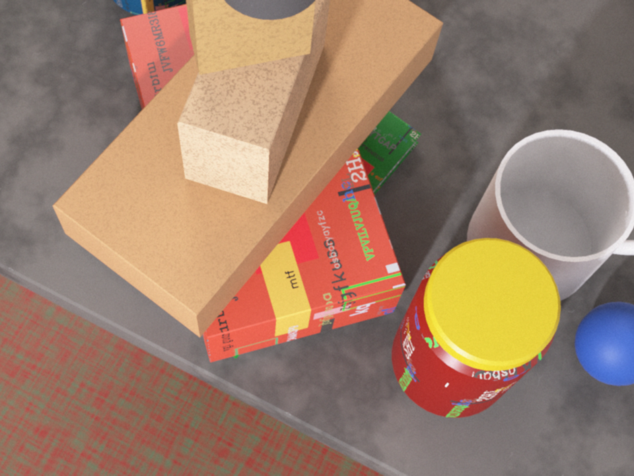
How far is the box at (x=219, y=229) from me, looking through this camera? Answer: 581 mm
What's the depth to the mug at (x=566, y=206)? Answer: 727 mm
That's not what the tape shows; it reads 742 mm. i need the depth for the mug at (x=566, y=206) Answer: 742 mm
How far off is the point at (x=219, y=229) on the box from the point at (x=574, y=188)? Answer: 272 mm
